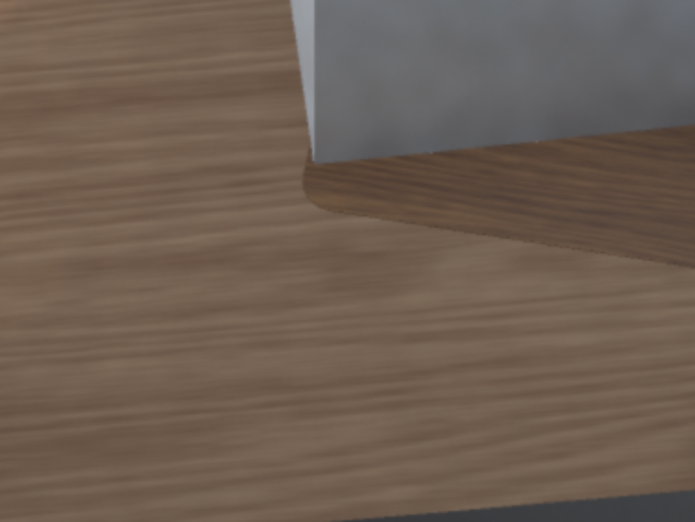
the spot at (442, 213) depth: 1.7 metres.
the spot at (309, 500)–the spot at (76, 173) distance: 0.2 metres.
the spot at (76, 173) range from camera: 1.7 metres.
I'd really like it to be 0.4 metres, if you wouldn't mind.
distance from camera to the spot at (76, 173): 1.7 metres.
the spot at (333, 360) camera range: 1.7 metres.
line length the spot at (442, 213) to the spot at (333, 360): 0.1 metres.
